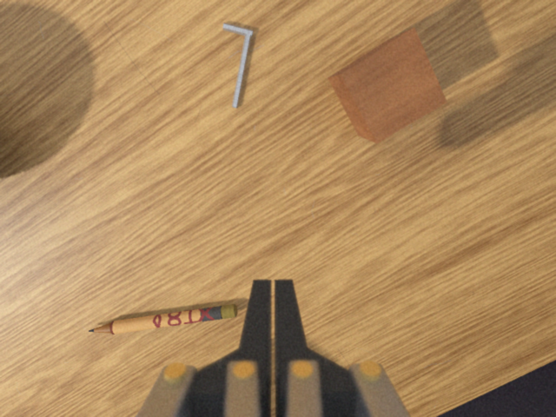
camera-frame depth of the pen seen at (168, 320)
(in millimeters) 212 mm.
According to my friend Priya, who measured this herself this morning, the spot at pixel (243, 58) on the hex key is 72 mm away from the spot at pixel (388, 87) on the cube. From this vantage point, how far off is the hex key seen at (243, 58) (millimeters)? 173 mm.
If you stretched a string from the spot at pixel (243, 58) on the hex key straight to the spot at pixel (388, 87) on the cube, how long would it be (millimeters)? 72 mm.
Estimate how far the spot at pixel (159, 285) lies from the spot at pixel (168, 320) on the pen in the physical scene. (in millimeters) 22 mm.
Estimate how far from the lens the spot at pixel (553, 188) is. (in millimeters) 201 mm.
